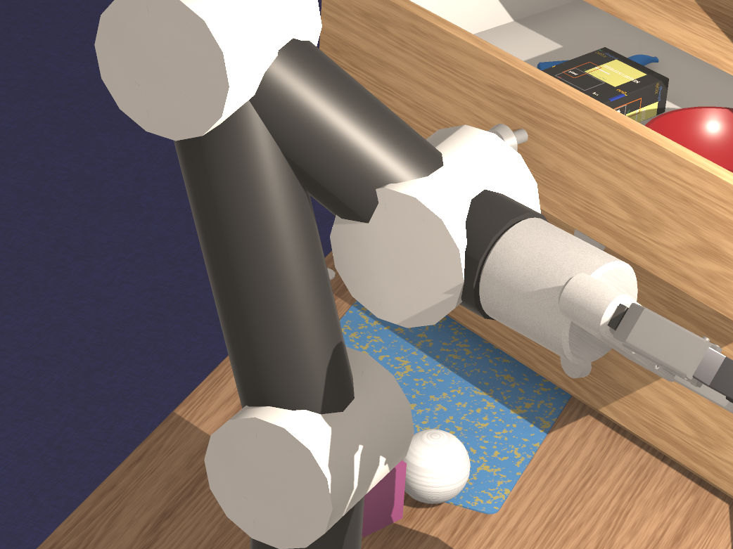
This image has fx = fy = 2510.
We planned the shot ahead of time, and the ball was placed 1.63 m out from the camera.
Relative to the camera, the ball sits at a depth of 1.63 m.
